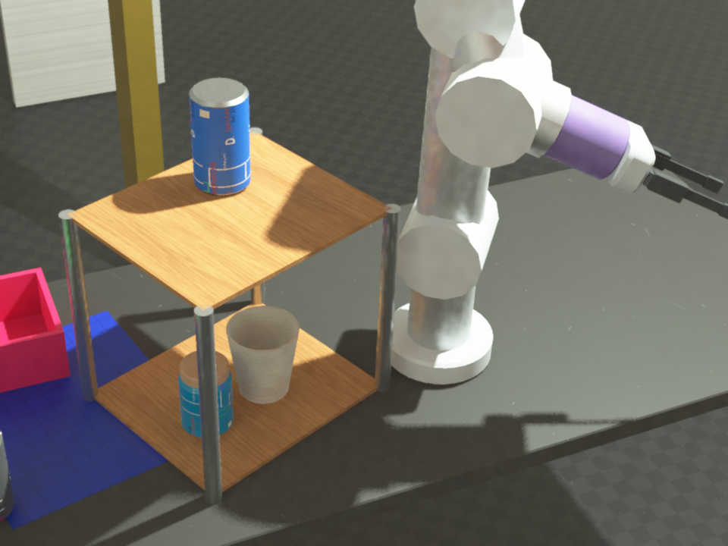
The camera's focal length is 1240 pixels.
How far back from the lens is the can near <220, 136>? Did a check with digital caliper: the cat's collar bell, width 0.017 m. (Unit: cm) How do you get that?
Physical size ≈ 6.5 cm
Edges: (191, 138), (249, 136)
Size in the image = sqrt((249 - 191)^2 + (138 - 136)^2) = 58 px
Depth = focal length * physical size / size in the image = 1240 * 6.5 / 58 = 139.0 cm
